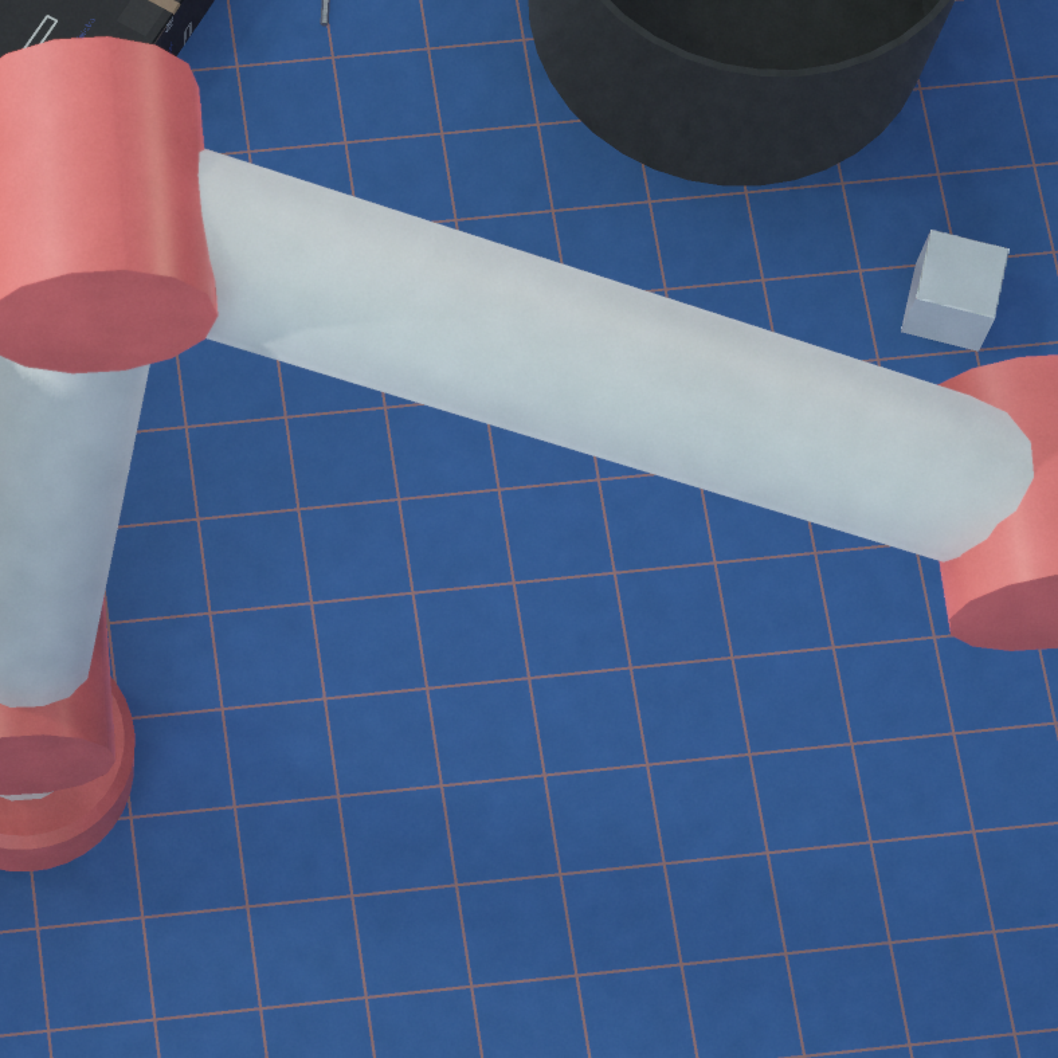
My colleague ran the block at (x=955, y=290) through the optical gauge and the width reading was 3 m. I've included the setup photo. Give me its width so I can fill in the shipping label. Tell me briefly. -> I think there's been a mix-up: it looks like 3 centimetres, not 3 m.
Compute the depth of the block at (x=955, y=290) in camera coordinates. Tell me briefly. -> It's 153 centimetres away.
